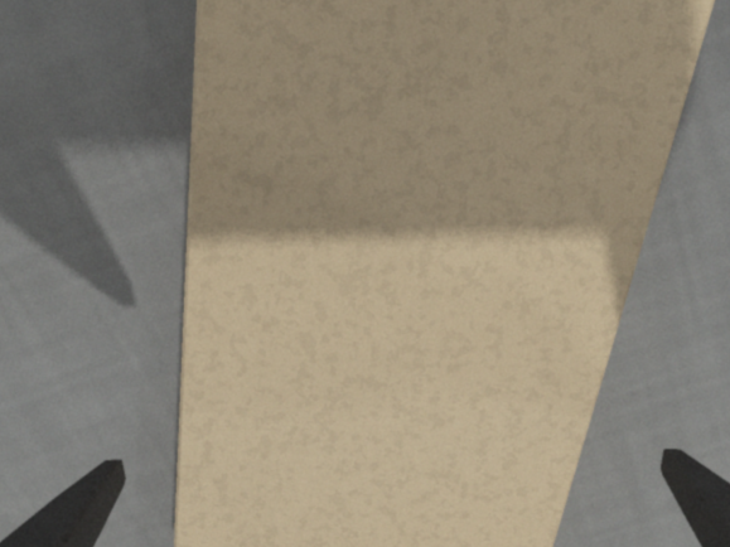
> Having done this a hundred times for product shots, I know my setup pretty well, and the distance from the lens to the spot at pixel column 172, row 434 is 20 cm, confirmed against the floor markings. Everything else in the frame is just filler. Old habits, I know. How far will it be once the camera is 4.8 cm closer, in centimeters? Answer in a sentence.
That would be 15.2 cm.
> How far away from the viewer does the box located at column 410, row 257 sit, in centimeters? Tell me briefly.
14.9 cm from the camera.
